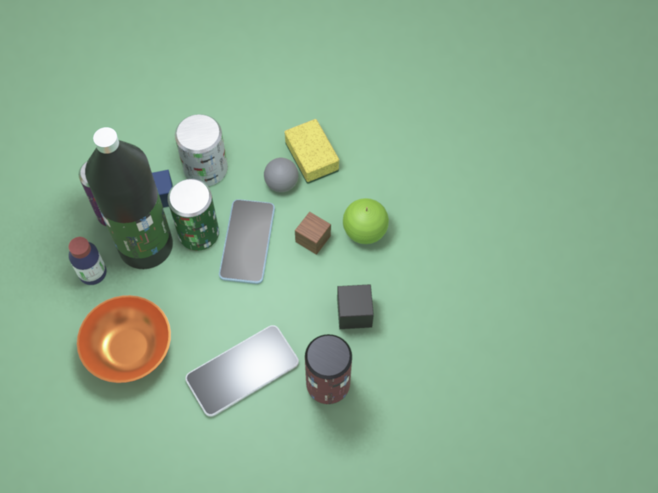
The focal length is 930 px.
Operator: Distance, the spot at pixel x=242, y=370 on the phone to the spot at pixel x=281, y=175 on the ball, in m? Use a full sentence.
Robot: Measured point to point, the spot at pixel x=242, y=370 on the phone and the spot at pixel x=281, y=175 on the ball are 0.32 metres apart.
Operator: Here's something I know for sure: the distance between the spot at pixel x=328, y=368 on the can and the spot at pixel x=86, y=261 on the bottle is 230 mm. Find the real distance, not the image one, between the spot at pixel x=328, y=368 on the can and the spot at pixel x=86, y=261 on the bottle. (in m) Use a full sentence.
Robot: In the real scene, the spot at pixel x=328, y=368 on the can and the spot at pixel x=86, y=261 on the bottle are separated by 0.23 metres, point to point.
